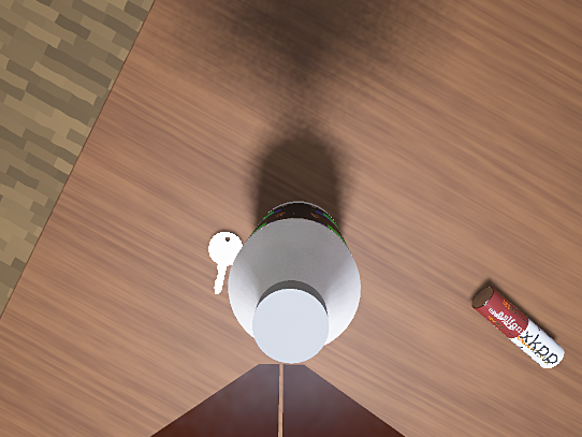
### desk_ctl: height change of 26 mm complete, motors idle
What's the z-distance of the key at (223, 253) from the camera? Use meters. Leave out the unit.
0.358

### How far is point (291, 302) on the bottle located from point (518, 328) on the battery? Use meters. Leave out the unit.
0.235

